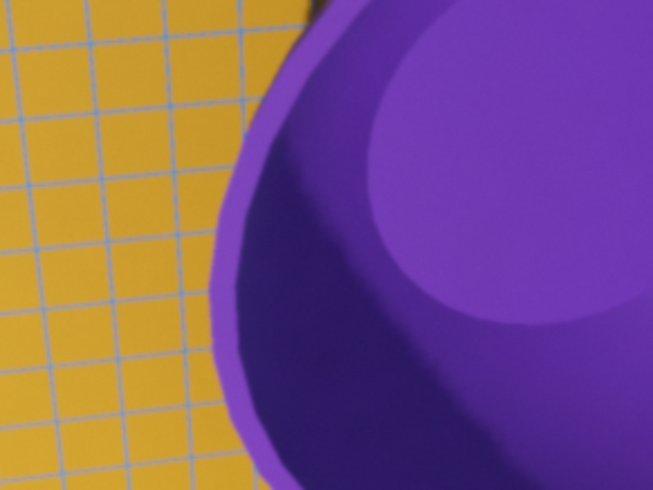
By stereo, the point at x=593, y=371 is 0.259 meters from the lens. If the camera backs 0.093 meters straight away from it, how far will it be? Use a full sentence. That would be 0.352 meters.
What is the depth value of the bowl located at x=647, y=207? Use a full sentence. The camera is separated from the bowl located at x=647, y=207 by 0.252 meters.
